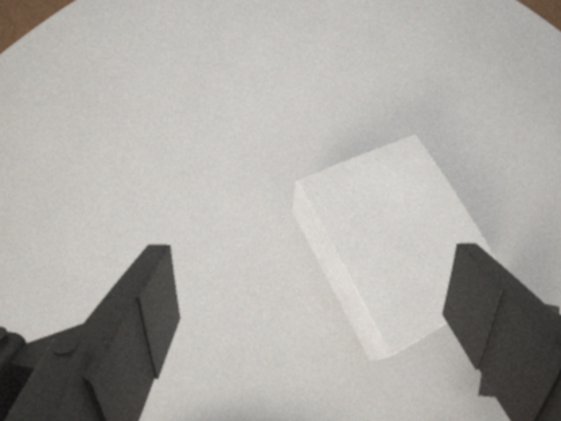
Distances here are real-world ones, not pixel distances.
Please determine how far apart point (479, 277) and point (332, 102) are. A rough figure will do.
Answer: Around 21 centimeters.
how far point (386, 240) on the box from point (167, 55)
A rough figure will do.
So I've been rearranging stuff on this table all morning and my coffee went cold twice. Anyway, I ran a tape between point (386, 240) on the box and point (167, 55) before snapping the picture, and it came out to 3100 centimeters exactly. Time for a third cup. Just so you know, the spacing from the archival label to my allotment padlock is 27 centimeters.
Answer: That 3100 centimeters doesn't fit this picture. I'd estimate 23 centimeters.
